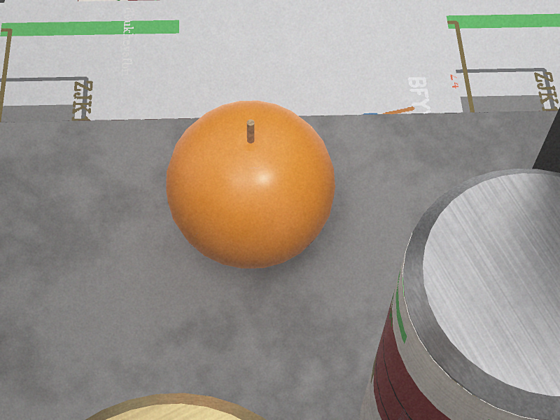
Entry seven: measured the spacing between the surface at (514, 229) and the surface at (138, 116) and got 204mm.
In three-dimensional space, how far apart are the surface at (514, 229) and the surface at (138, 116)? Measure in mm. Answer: It's 204mm.
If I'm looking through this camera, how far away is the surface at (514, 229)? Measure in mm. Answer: The camera is 234mm from the surface at (514, 229).
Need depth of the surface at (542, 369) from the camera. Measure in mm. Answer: 216mm.
